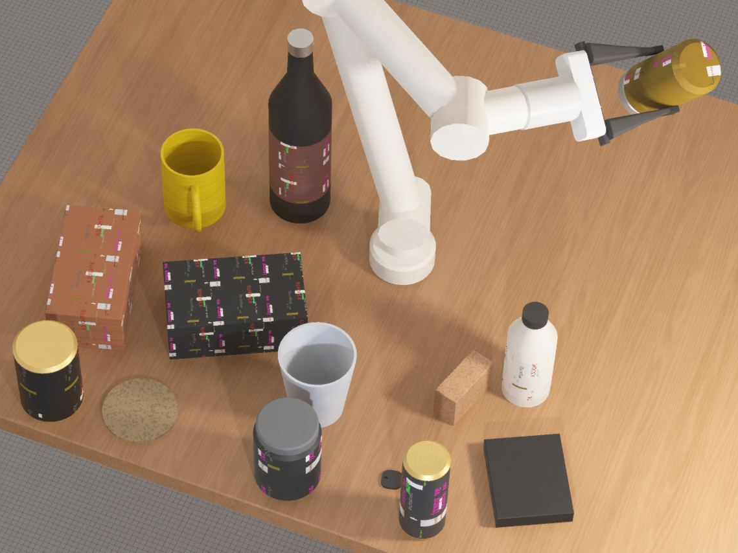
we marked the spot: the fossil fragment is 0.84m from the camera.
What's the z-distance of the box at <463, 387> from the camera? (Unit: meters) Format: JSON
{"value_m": 2.91}
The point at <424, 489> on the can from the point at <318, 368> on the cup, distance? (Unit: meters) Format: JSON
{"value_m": 0.26}
